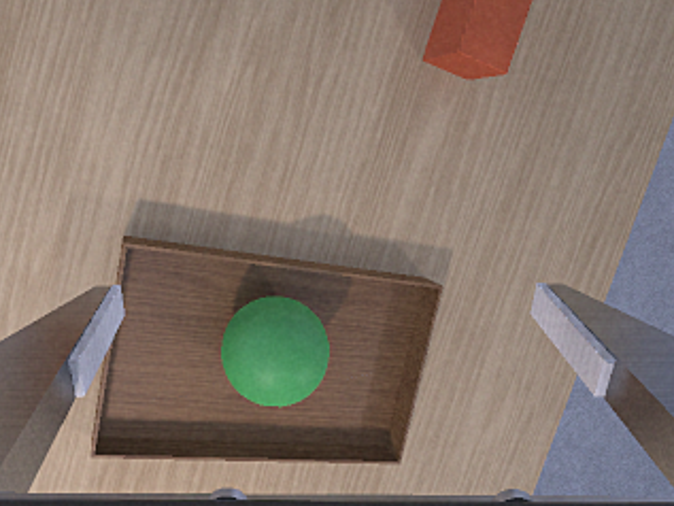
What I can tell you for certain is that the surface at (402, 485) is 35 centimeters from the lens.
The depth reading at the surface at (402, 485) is 35 centimeters.
